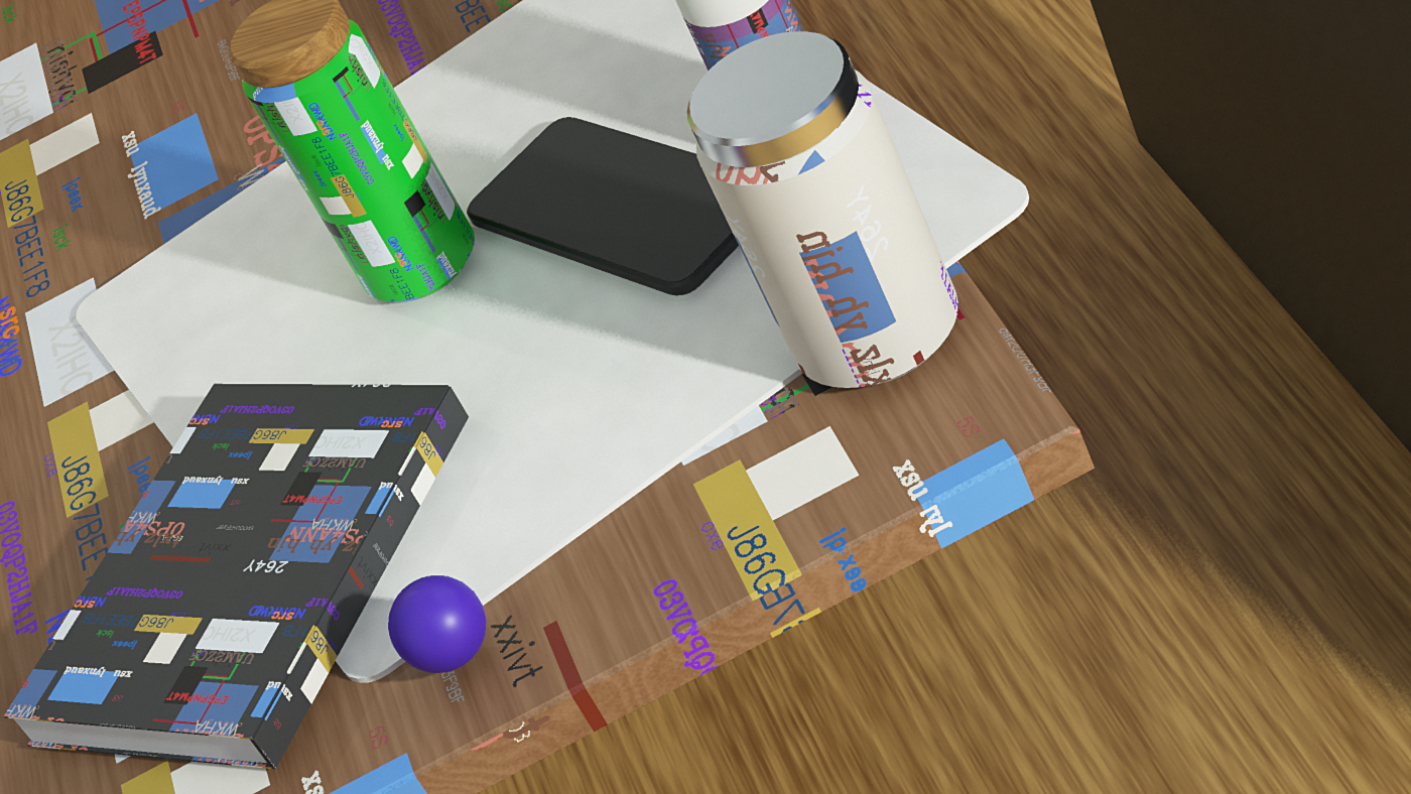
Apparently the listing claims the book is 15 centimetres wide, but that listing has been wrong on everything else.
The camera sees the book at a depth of 119.2 centimetres.
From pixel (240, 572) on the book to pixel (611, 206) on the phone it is 25.5 centimetres.
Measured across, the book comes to 20 centimetres.
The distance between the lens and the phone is 130.6 centimetres.
